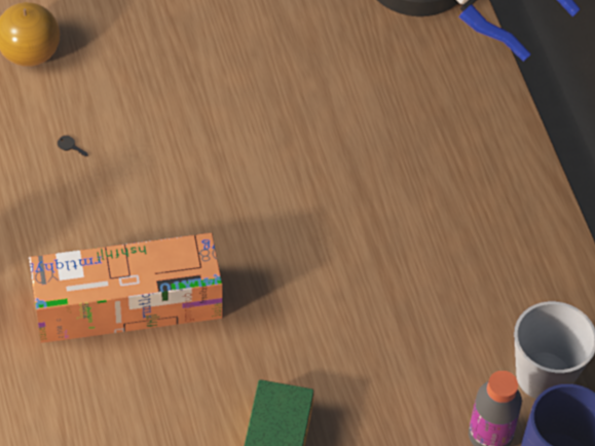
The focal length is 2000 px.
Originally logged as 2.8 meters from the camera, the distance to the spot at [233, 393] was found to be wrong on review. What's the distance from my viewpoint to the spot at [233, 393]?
~2.15 meters
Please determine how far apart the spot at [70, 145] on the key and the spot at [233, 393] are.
~0.38 meters
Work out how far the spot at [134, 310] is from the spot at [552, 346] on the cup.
~0.46 meters
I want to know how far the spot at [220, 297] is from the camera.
~2.17 meters
